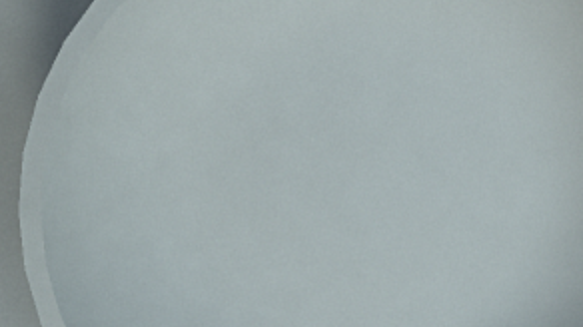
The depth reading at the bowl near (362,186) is 17.8 cm.
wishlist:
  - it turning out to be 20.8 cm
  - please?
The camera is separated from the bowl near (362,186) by 17.8 cm.
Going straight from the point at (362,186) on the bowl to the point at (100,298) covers 4.2 cm.
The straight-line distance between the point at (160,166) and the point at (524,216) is 5.6 cm.
